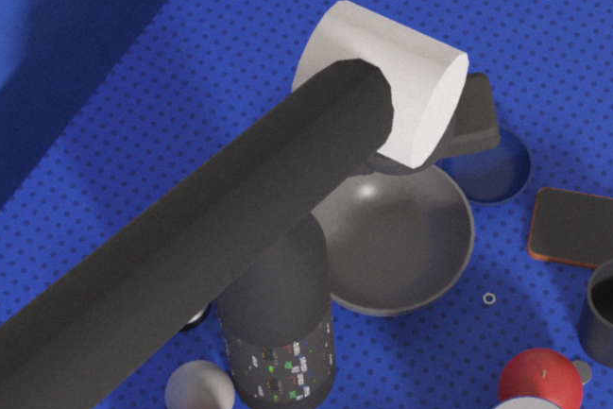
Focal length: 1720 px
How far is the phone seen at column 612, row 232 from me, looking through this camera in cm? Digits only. 147.5
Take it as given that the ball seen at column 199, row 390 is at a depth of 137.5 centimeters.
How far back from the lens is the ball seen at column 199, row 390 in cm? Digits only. 137.5
